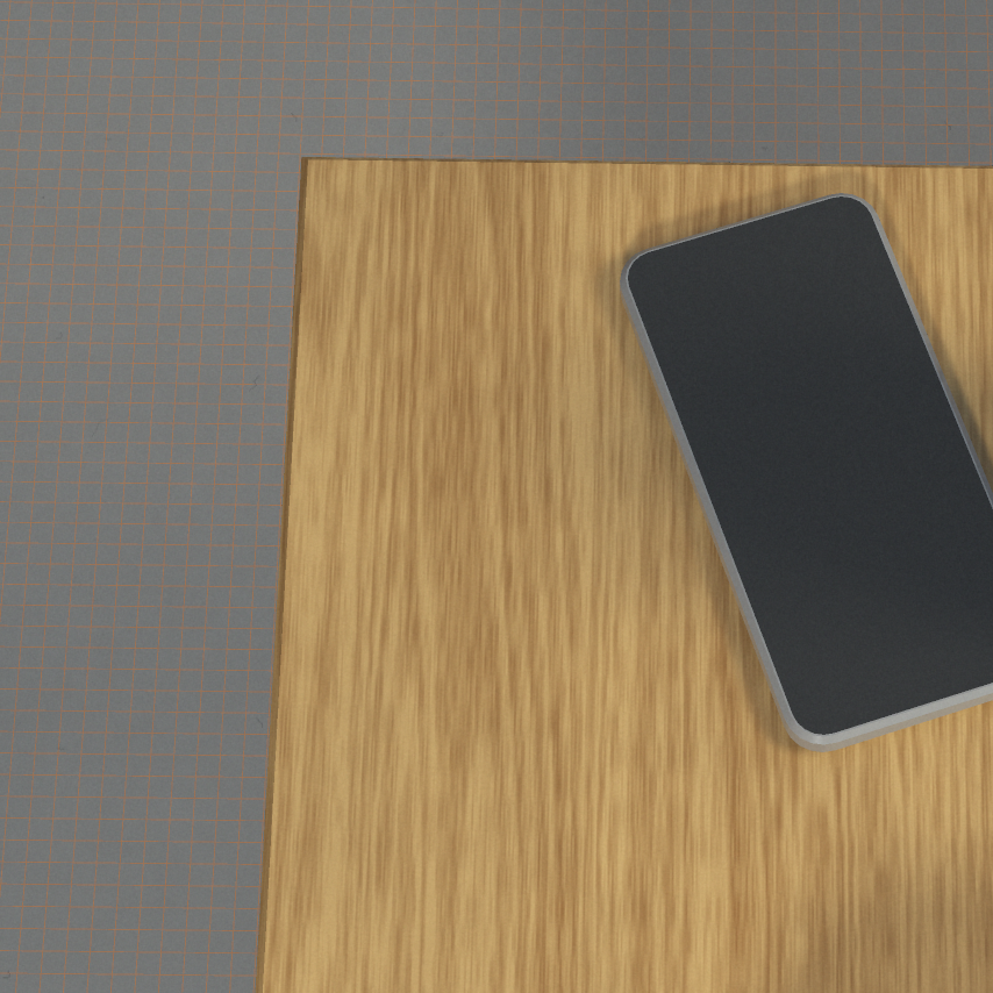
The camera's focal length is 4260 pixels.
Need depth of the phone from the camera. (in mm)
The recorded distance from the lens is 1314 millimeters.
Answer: Based on your figure, 1314 millimeters.
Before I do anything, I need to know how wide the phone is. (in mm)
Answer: 87 millimeters wide.
